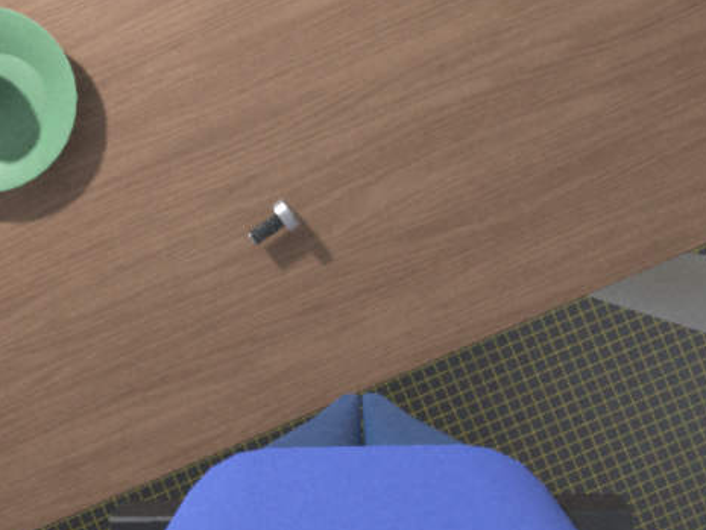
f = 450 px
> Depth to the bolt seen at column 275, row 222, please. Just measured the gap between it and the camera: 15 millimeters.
I think there's been a mix-up: it looks like 398 millimeters, not 15 millimeters.
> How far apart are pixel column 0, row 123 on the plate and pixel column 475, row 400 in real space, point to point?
1352 millimeters.
